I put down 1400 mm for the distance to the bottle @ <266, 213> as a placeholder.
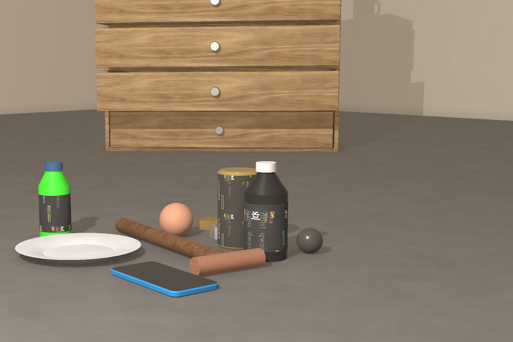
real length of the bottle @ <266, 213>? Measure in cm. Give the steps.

Depth ≈ 126.3 cm
Edge pixels: (265, 256), (266, 161)
Span in the image = √((266 - 265)² + (256 - 161)²) = 95 px
Focal length ≈ 870 px
Real span = depth × span in the image / focal length = 126.3 × 95 / 870 = 13.8 cm
